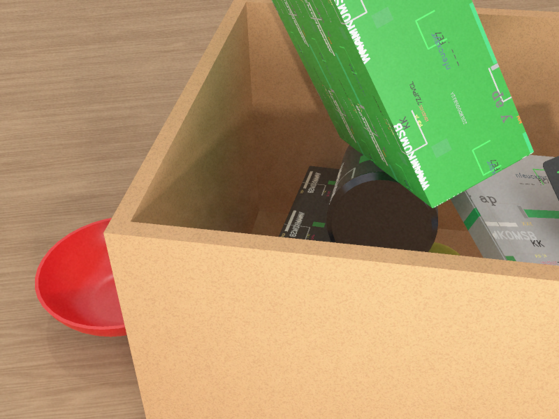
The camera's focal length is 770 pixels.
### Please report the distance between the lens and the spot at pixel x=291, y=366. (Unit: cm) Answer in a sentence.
The distance between the lens and the spot at pixel x=291, y=366 is 44.1 cm.

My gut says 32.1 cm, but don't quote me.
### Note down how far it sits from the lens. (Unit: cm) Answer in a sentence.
The spot at pixel x=291, y=366 sits 44.1 cm from the camera.

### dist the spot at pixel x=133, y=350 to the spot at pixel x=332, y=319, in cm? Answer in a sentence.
Taking depth into account, the spot at pixel x=133, y=350 and the spot at pixel x=332, y=319 are 12.8 cm apart.

